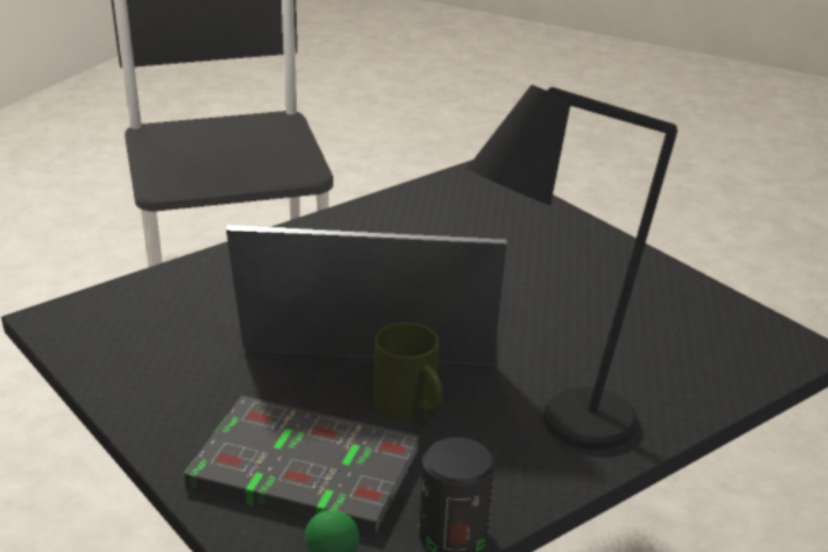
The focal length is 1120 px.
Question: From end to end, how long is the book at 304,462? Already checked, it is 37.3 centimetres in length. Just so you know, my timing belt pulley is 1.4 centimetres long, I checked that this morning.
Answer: 37.3 centimetres, as you mentioned.

